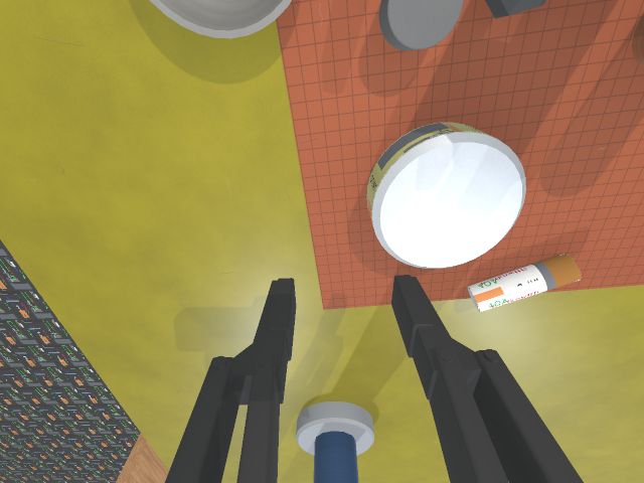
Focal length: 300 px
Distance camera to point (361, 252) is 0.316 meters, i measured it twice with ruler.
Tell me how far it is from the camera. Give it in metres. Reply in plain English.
It's 0.316 meters, as stated.
